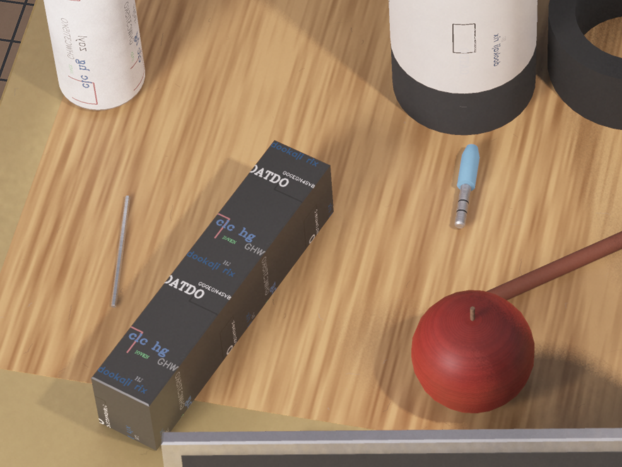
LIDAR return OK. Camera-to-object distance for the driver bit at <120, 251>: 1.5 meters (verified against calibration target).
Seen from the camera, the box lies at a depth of 1.4 meters.
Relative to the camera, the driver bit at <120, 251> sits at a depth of 1.5 meters.
